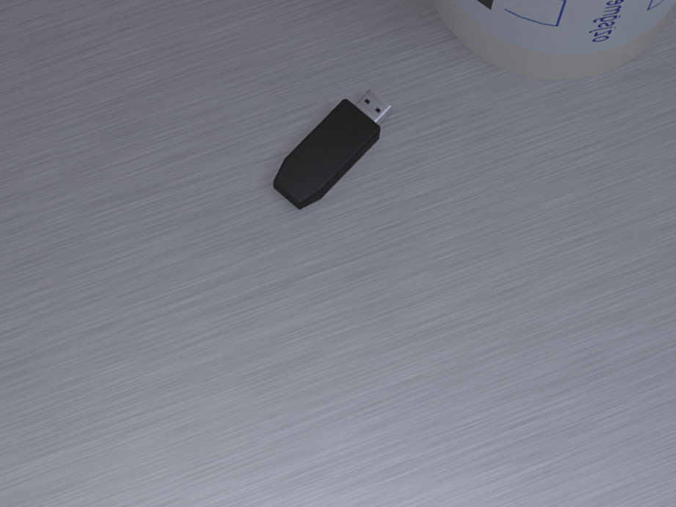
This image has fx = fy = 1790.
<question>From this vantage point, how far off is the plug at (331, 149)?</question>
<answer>0.447 m</answer>
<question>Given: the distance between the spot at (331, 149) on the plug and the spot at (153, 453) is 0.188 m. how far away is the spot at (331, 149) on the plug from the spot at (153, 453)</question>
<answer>0.188 m</answer>
